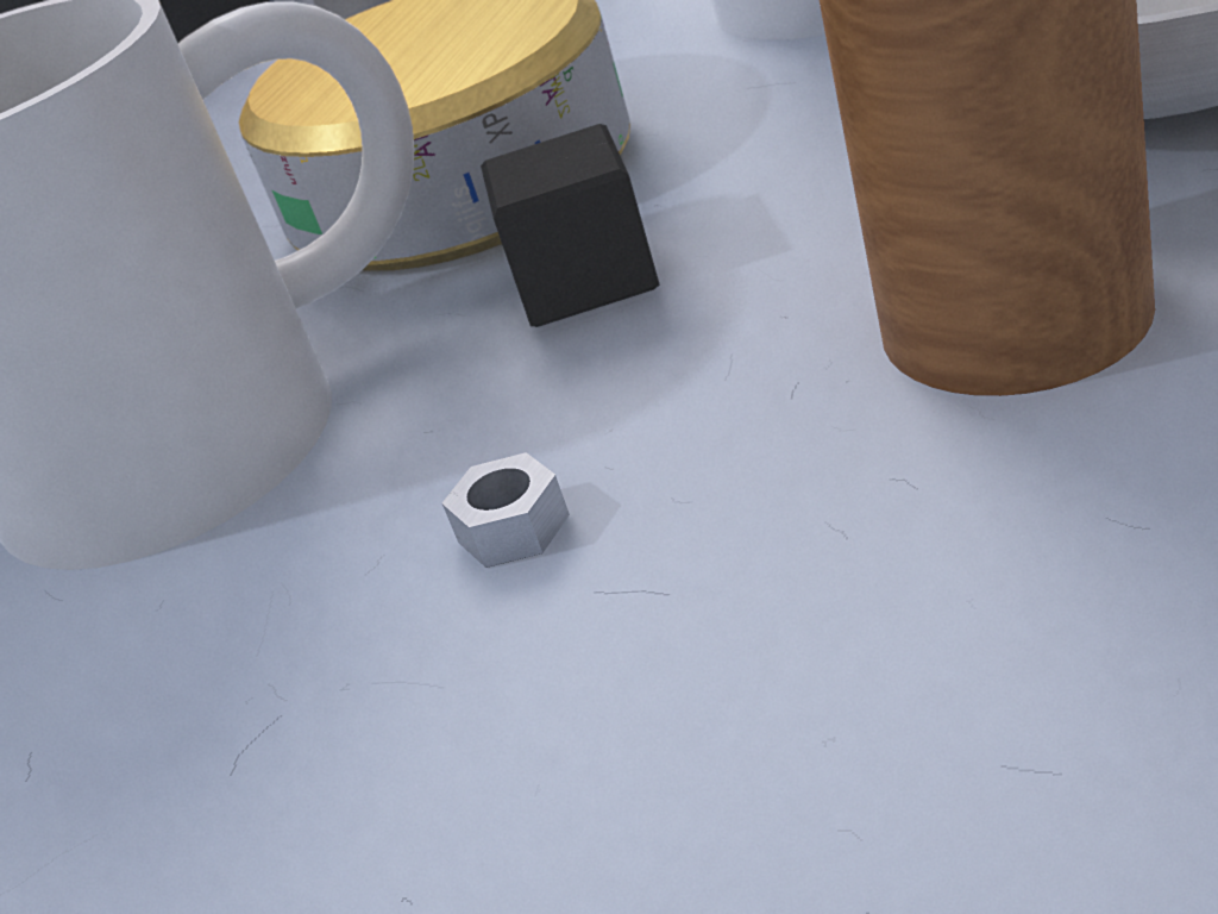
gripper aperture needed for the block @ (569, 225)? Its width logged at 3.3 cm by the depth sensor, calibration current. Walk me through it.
Physical size ≈ 3.3 cm (from the question)
So the width is 3.3 cm.
